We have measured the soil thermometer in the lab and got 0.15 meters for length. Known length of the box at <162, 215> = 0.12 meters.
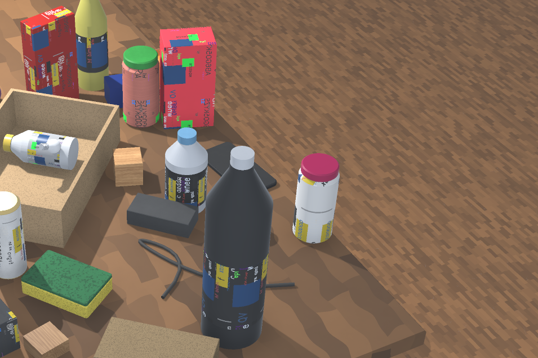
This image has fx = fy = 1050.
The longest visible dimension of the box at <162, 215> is 0.12 meters.
